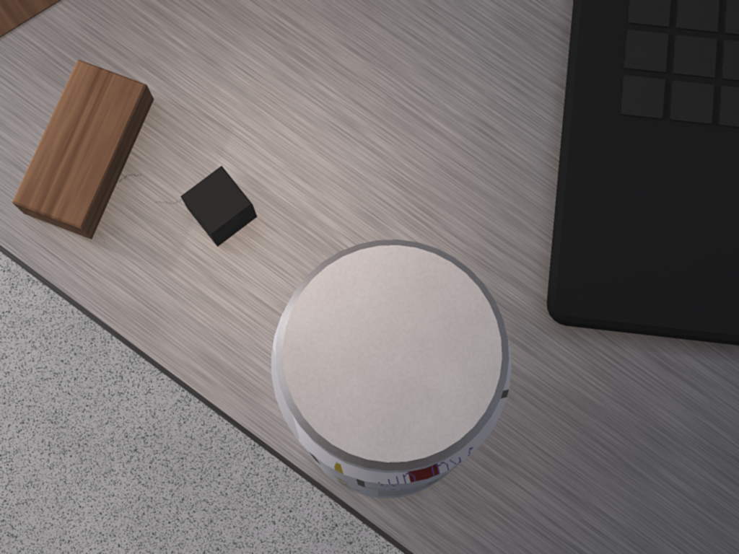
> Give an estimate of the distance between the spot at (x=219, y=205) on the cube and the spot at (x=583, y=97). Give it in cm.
Roughly 14.7 cm.
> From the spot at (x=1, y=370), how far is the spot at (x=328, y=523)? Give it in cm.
Approximately 35.2 cm.
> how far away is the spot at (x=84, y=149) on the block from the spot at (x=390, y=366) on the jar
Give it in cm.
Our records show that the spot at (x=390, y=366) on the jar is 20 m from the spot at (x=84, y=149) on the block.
Roughly 20.3 cm. The 20 m figure must have the wrong number or unit.
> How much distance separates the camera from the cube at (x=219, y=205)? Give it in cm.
The cube at (x=219, y=205) sits about 46.1 cm away.
